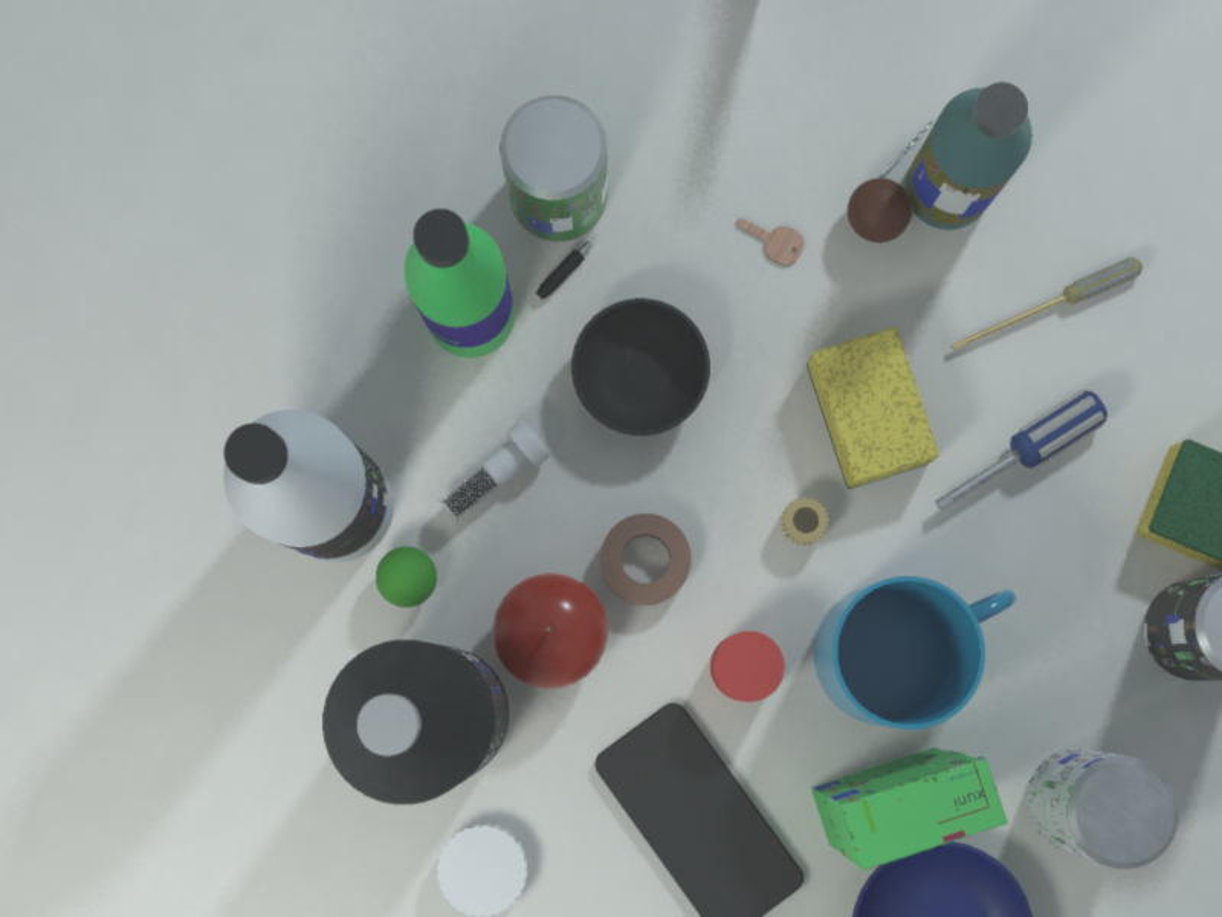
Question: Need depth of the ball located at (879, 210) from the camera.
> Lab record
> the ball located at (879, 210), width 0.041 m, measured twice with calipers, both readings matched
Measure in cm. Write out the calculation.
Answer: Actual span ≈ 4.1 cm, as given
Endpoints: (848, 210), (911, 210)
Apparent span = 911 − 848 = 63 px
Focal length ≈ 1940 px
Distance = focal length × actual span / apparent span = 1940 × 4.1 / 63 = 126.3 cm
